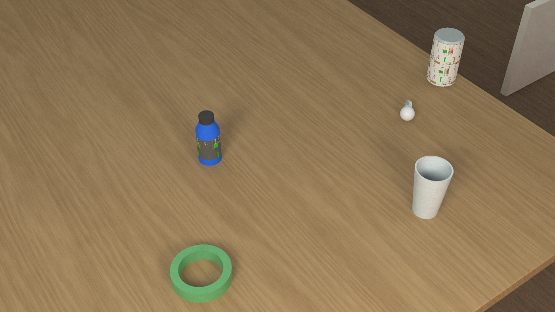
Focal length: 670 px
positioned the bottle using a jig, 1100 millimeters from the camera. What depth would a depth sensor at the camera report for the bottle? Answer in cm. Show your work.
Depth ≈ 110.0 cm (as stated)
There's nothing to calculate: the depth is 110.0 cm.
